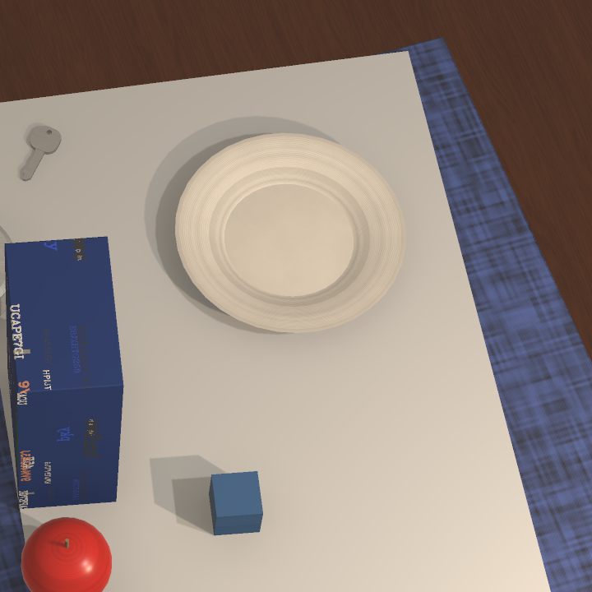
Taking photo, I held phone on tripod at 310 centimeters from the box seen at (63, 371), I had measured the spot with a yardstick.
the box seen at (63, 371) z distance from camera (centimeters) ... 310
